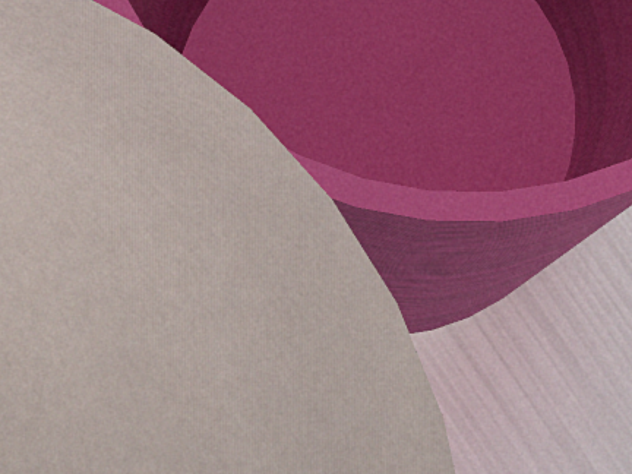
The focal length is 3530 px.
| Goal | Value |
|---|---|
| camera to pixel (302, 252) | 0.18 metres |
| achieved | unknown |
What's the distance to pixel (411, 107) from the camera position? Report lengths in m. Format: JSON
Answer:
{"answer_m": 0.46}
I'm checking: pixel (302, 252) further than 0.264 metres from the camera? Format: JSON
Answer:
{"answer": false}
